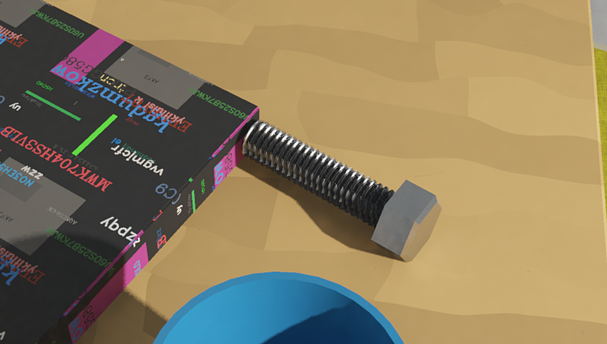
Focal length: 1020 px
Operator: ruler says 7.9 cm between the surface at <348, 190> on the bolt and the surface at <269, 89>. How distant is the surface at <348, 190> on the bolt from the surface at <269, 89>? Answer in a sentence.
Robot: You said it's 7.9 cm.
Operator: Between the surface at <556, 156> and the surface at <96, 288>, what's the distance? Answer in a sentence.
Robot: It comes to 19.6 cm.
